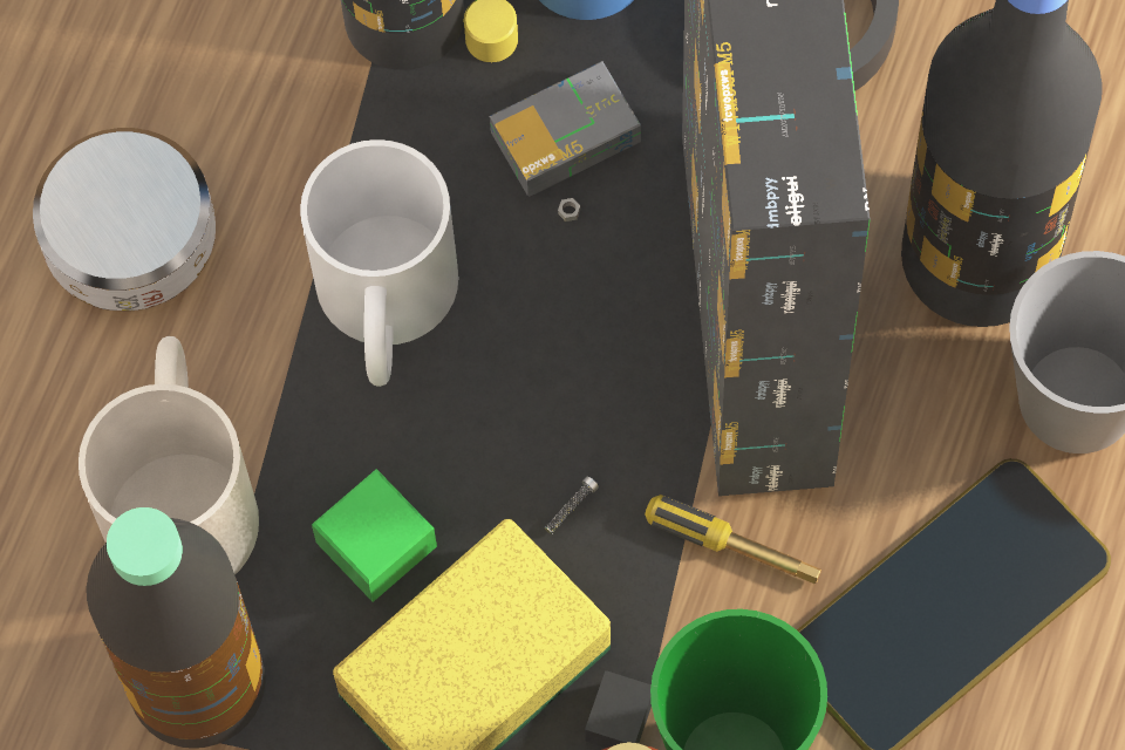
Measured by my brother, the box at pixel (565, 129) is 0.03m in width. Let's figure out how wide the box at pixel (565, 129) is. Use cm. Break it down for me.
Physical size: about 3.0 cm (your figure)
There's nothing to calculate: the width is 3.0 cm.
